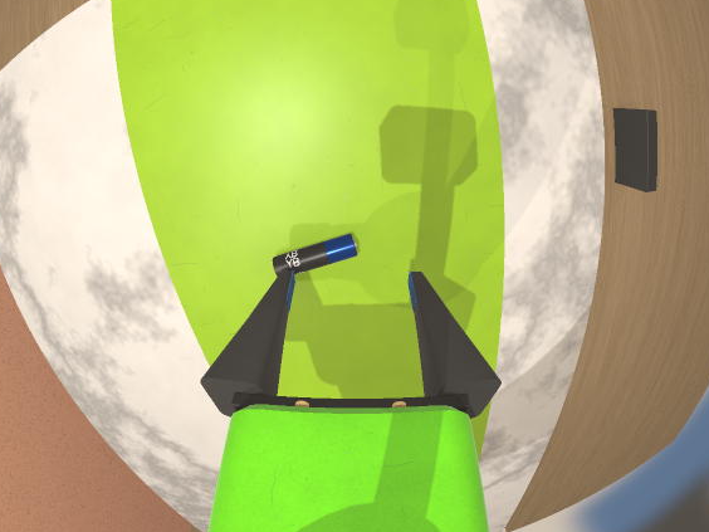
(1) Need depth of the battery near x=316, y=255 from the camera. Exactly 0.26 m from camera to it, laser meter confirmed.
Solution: 0.26 m.
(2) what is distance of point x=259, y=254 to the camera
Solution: It's 0.276 m away.
